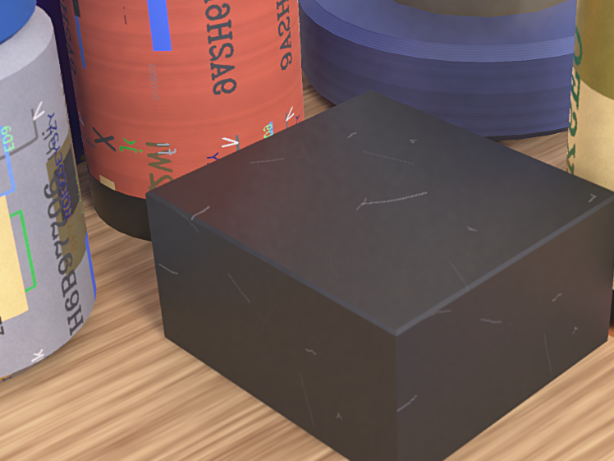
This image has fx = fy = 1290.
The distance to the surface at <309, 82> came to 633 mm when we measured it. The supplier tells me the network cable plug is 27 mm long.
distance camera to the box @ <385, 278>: 385 mm
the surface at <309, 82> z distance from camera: 633 mm
